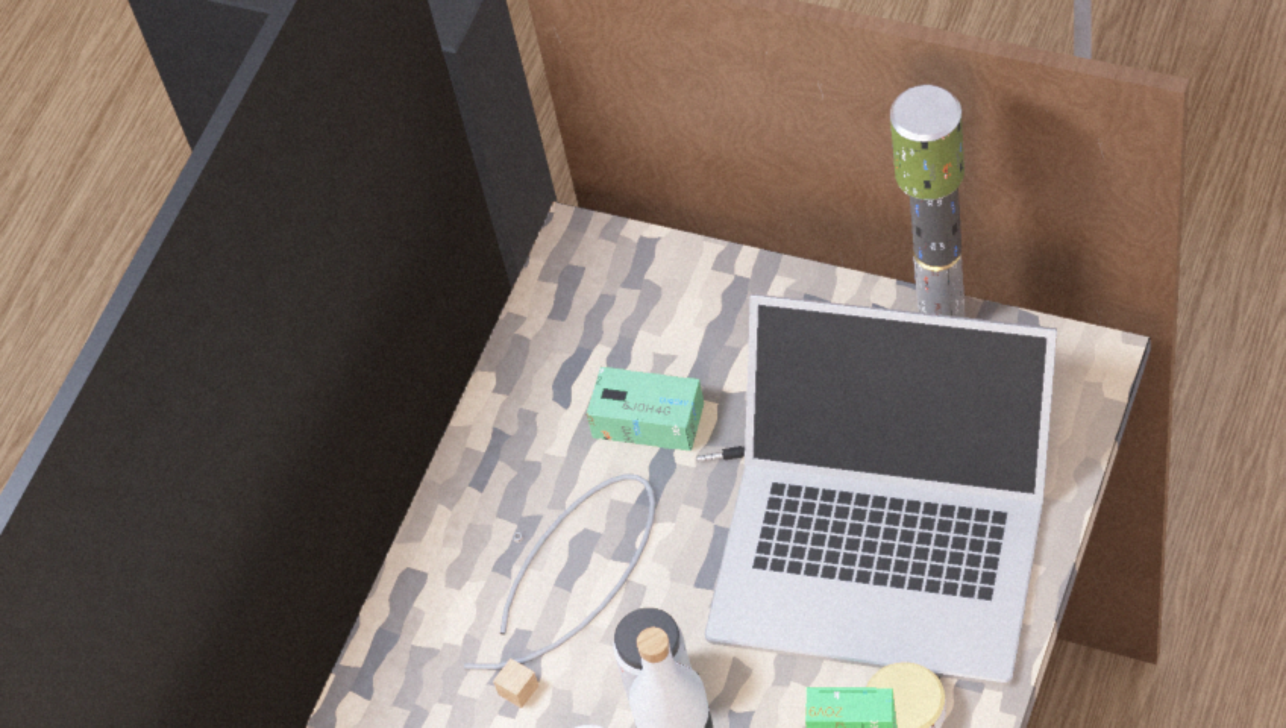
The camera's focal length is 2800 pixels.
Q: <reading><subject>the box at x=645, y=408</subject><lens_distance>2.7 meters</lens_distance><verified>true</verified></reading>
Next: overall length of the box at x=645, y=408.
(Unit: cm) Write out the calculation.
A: Depth = 270.0 cm (your figure)
Edge pixels: (590, 401), (700, 416)
Size in the image = sqrt((700 - 590)^2 + (416 - 401)^2) = 111 px
Physical size = depth * size in the image / focal length = 270.0 * 111 / 2800 = 10.7 cm
